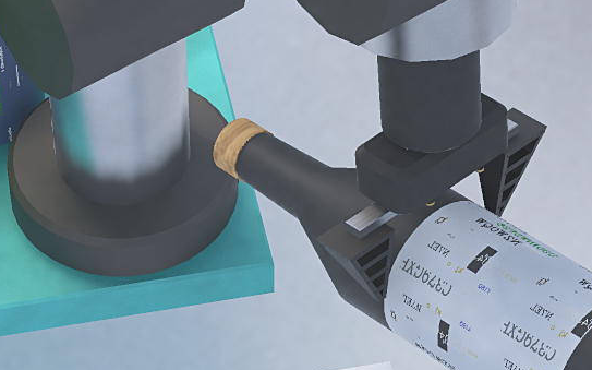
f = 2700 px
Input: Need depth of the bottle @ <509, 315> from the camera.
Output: Its depth is about 4.2 feet.
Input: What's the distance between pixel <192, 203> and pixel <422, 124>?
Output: Around 1.3 feet.
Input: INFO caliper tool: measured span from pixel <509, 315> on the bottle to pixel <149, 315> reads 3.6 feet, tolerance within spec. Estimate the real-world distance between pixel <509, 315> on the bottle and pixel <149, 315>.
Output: You said it's 3.6 feet.
